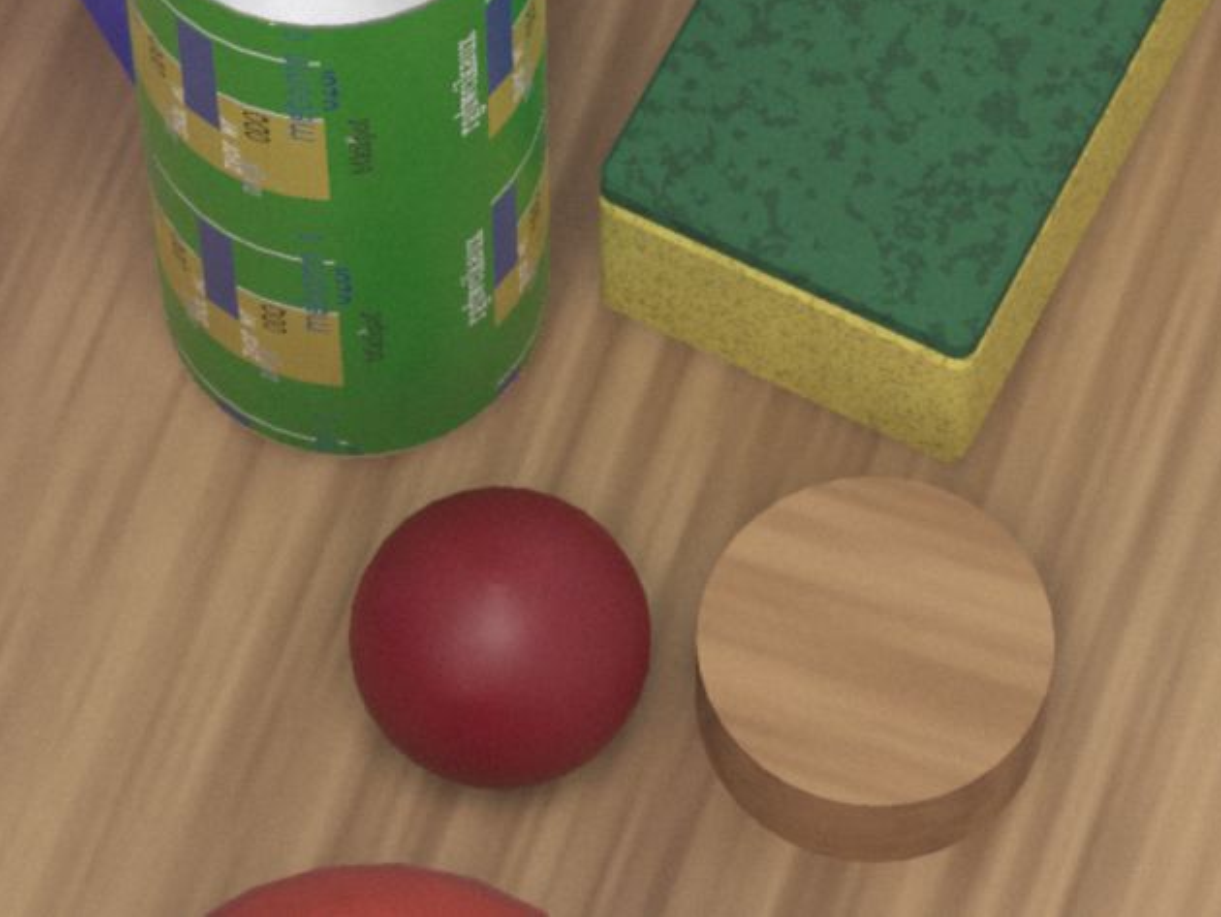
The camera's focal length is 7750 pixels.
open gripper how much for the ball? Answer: 3.9 centimetres
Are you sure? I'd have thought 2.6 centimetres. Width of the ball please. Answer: 3.9 centimetres
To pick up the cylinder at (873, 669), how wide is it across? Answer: 4.6 centimetres
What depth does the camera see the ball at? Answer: 99.8 centimetres
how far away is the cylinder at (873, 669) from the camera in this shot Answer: 101.4 centimetres
